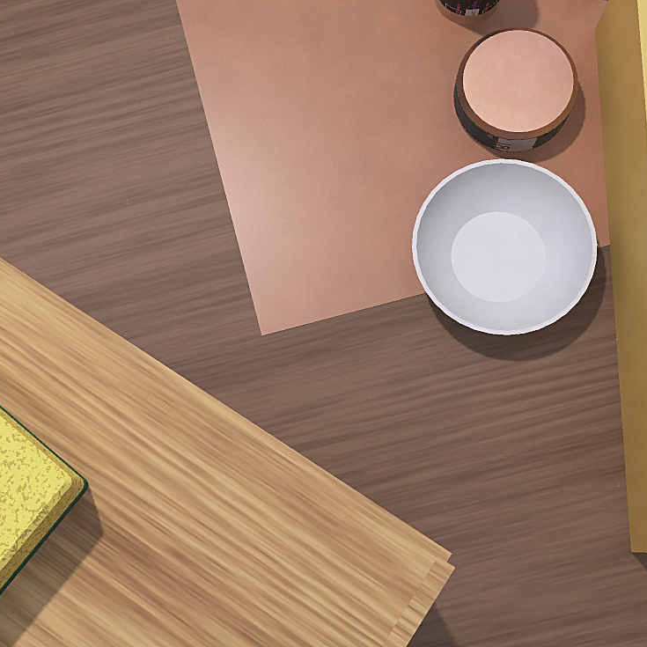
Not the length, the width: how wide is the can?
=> About 8.4 cm.
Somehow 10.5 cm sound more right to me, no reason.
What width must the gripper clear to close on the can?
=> 8.4 cm, roughly.
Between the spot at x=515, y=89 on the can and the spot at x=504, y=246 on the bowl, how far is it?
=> It comes to 11.2 cm.
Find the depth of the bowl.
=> Roughly 82.5 cm from the viewpoint.
